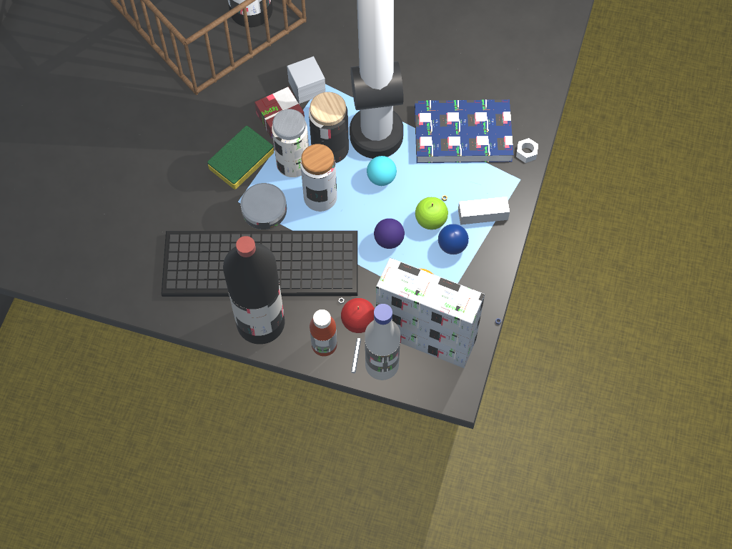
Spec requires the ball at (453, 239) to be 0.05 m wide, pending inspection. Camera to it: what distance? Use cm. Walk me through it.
Real span ≈ 5.5 cm
Endpoints: (438, 239), (468, 239)
Span in the image = 468 - 438 = 30 px
Focal length ≈ 1280 px
Depth = focal length · real span / span in the image = 1280 · 5.5 / 30 = 234.7 cm
